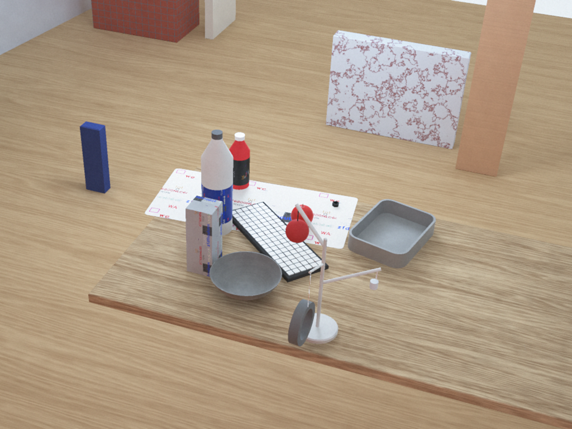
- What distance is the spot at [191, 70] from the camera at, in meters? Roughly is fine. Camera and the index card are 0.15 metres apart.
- That's 5.1 metres.
